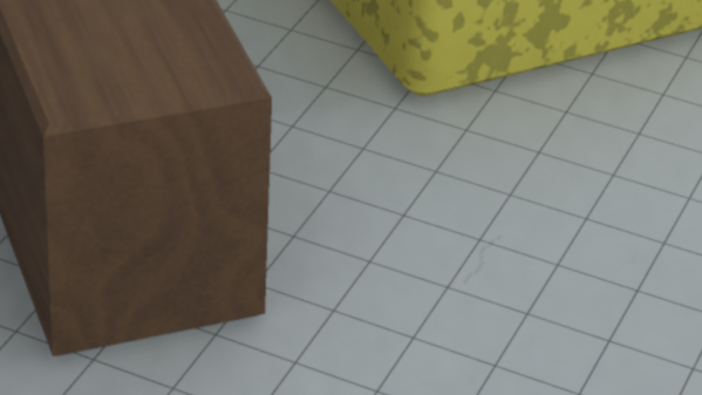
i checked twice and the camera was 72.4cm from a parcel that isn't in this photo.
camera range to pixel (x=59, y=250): 27.4cm
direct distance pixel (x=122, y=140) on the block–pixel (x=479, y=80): 8.5cm
